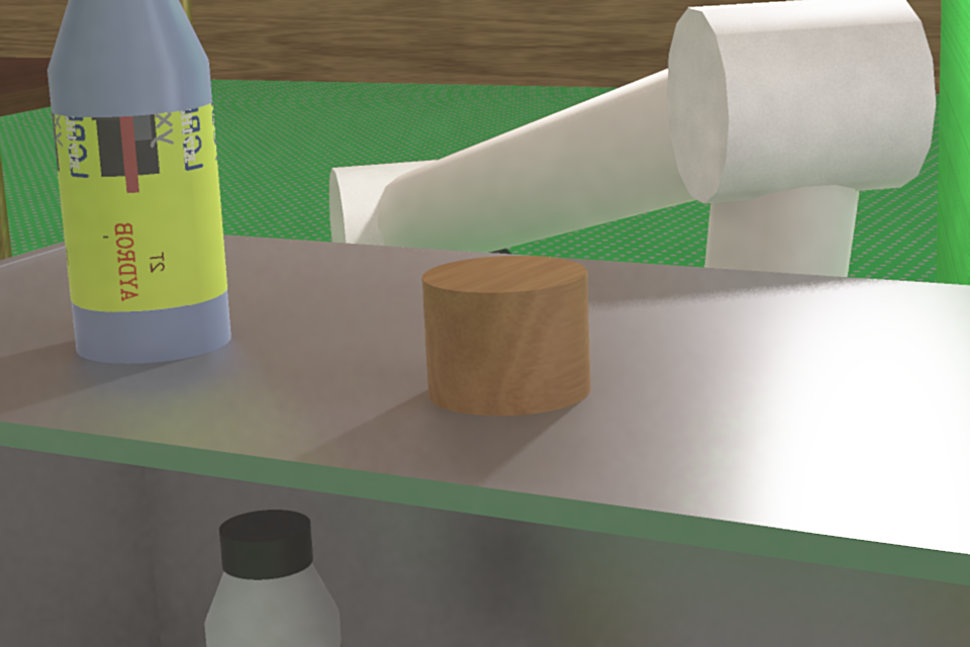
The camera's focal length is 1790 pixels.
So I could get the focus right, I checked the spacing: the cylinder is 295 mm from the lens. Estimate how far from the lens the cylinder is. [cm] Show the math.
Depth = 29.5 cm, as given
So the depth is 29.5 cm.
